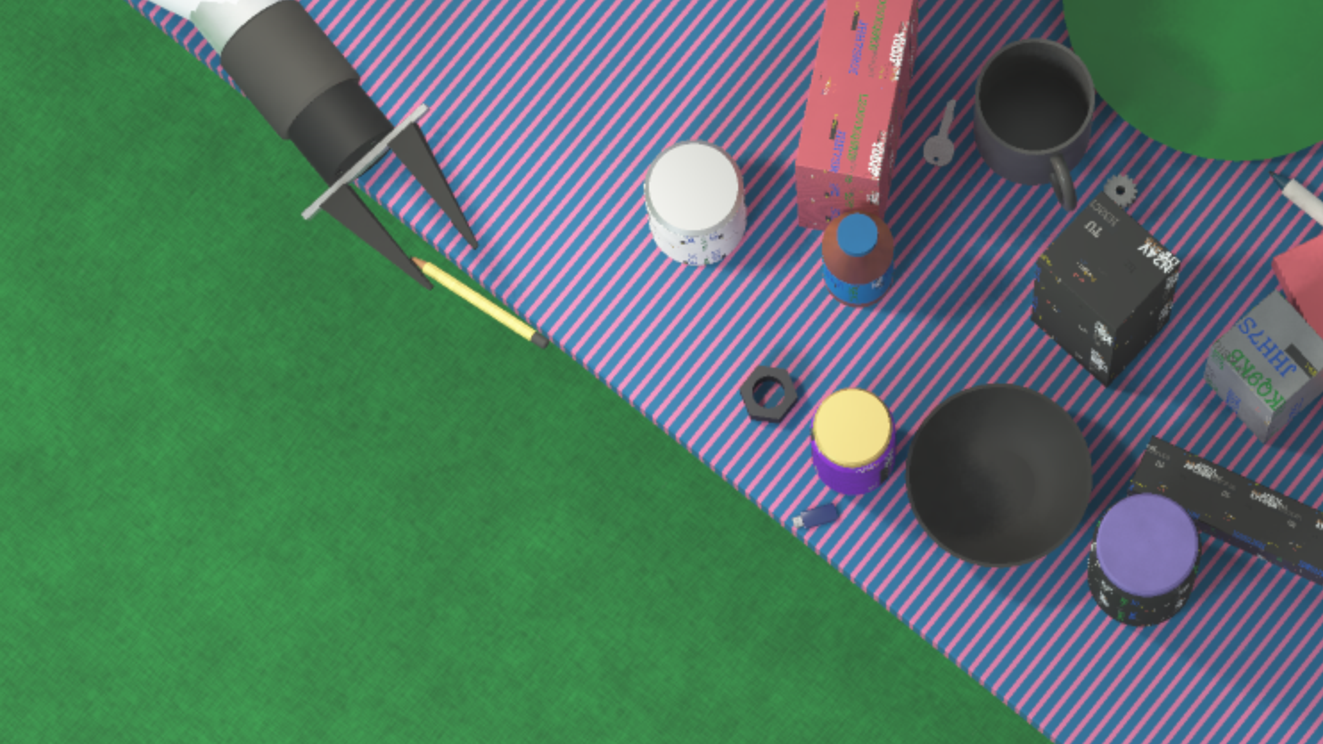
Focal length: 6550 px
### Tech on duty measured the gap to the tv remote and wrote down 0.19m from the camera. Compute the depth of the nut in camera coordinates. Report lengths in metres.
4.9m

